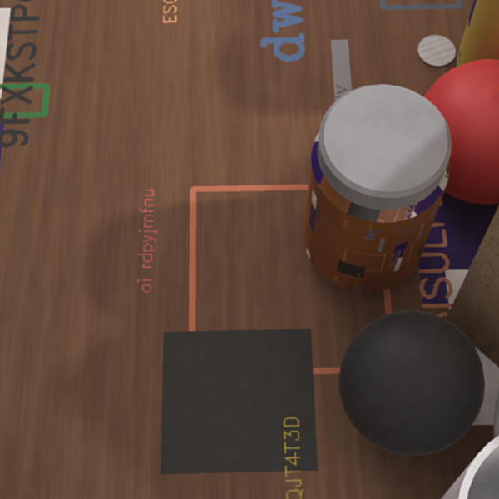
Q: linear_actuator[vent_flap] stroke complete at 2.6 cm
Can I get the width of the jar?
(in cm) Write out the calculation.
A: Depth ≈ 44.6 cm
Endpoints: (310, 167), (437, 209)
Apparent size = √((437 − 310)² + (209 − 167)²) = 134 px
Focal length ≈ 990 px
Physical size = depth × apparent size / focal length = 44.6 × 134 / 990 = 6.0 cm
